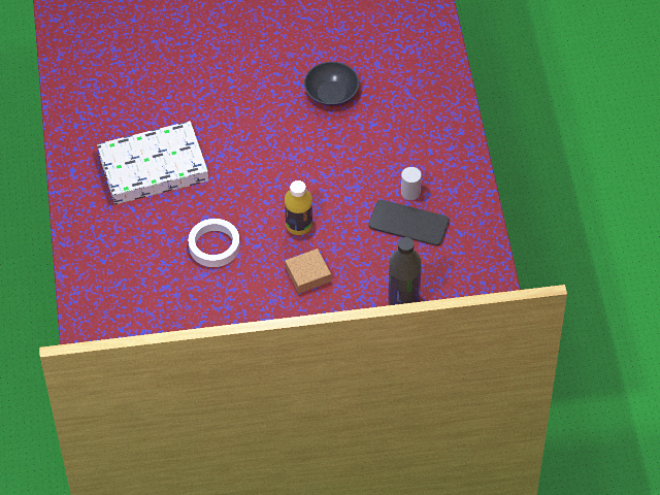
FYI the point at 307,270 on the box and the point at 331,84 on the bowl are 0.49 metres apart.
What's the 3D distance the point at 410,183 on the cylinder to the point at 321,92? 0.33 metres
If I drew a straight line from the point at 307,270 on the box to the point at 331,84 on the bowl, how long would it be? I get 0.49 metres.
